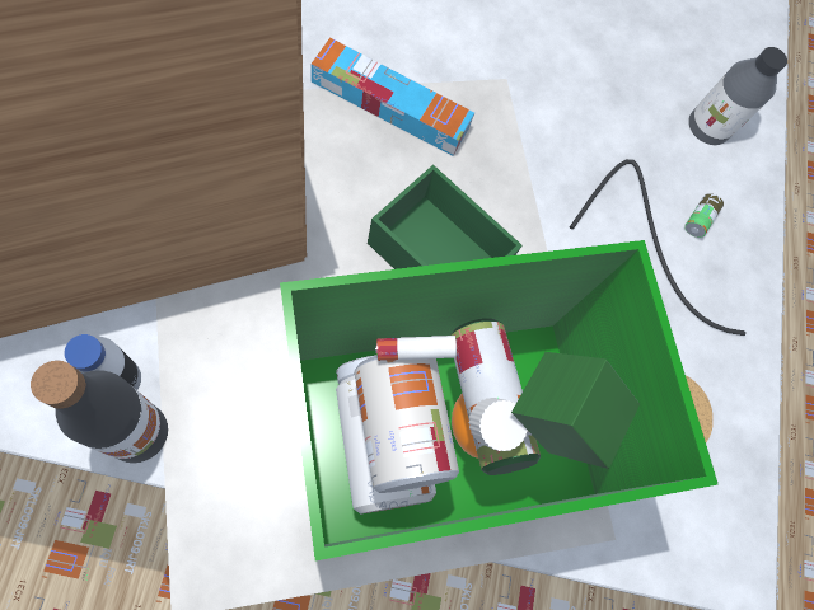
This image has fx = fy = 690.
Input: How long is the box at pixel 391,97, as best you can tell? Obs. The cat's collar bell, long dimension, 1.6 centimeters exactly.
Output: Approximately 19.7 centimeters.
